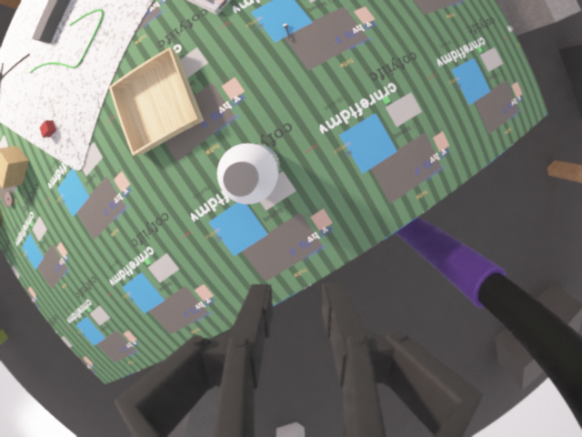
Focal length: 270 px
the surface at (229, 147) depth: 349mm.
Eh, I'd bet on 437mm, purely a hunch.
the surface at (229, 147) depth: 349mm.
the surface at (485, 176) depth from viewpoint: 1177mm.
